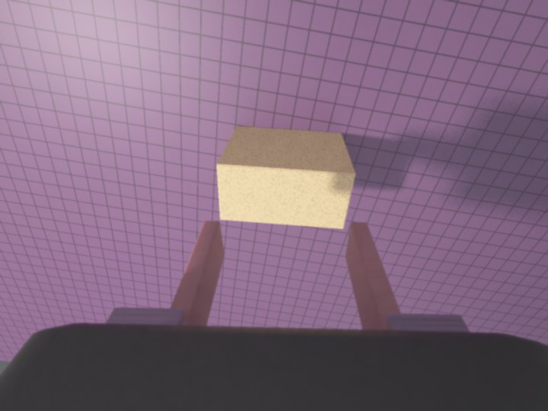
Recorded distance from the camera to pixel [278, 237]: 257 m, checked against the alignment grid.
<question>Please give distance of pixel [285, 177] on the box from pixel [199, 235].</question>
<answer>around 73 mm</answer>
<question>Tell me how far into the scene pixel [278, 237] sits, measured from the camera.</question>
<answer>257 m can't be right. It looks like about 257 mm.</answer>
